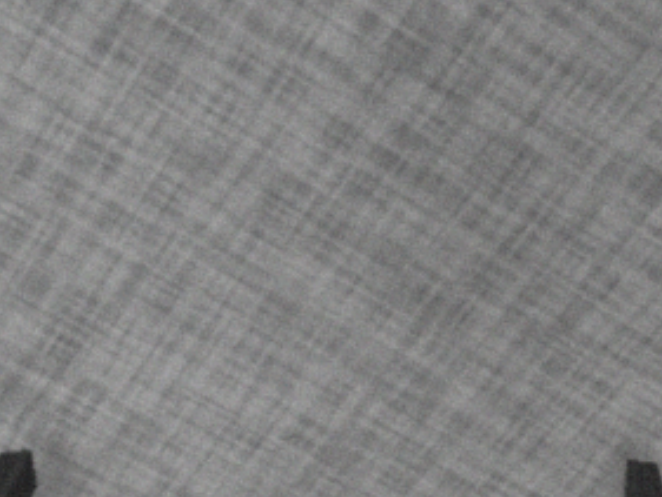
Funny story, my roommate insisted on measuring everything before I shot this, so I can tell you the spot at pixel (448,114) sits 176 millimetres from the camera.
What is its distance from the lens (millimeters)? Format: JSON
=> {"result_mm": 176}
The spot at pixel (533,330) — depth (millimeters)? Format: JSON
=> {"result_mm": 192}
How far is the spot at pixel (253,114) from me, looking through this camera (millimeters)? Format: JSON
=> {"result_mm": 179}
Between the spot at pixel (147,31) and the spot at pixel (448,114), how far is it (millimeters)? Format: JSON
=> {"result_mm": 43}
